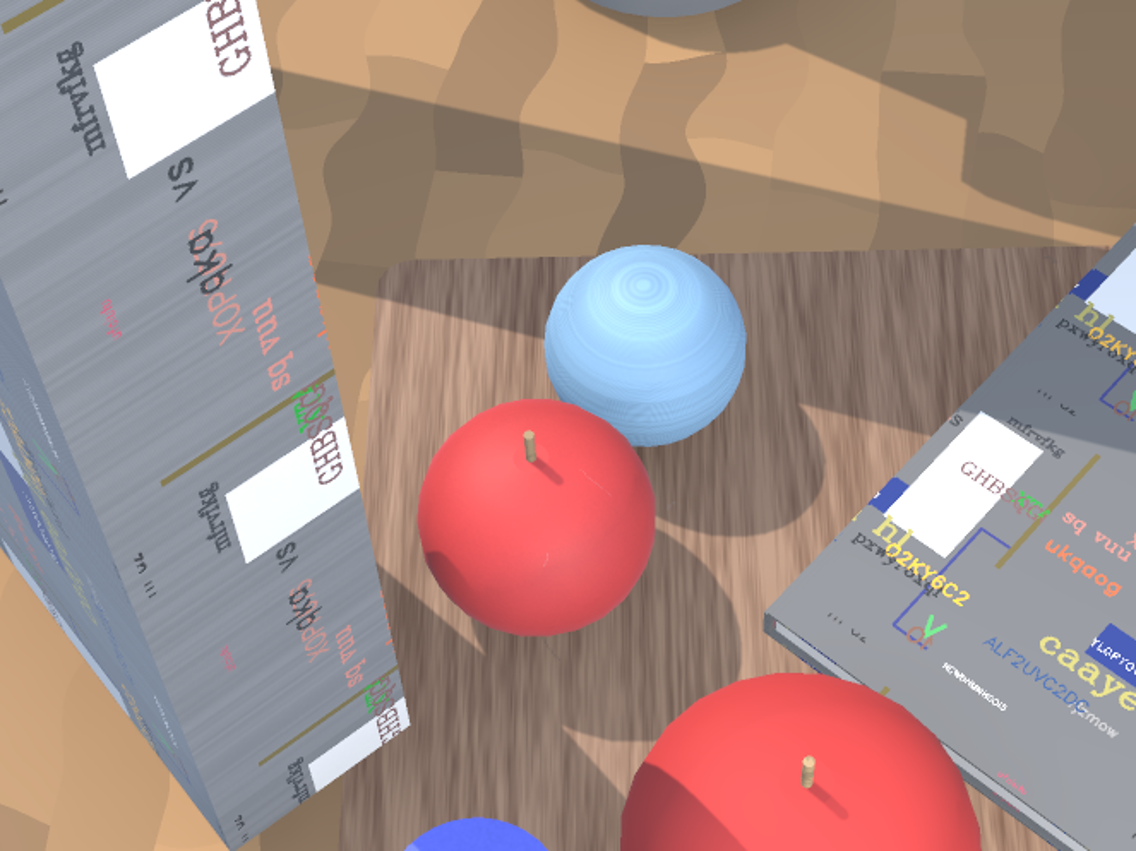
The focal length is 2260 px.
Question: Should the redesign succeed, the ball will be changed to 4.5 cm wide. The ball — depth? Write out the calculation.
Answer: Actual size ≈ 5.1 cm
Edges: (562, 290), (732, 393)
Size in pixels = √((732 − 562)² + (393 − 290)²) = 199 px
Distance from the camera = focal length × actual size ÷ size in pixels = 2260 × 5.1 ÷ 199 = 57.9 cm
